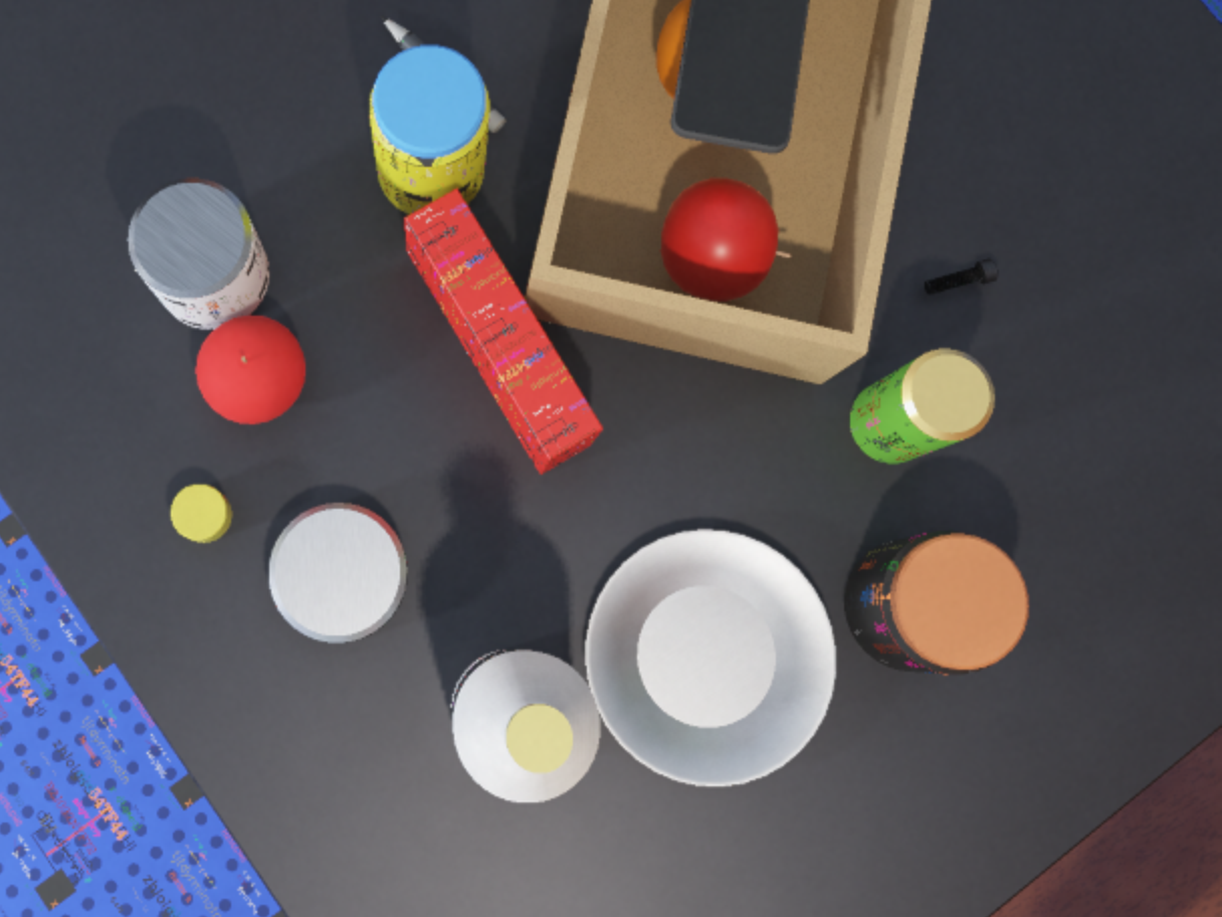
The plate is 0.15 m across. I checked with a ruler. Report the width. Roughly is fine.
0.15 m wide.
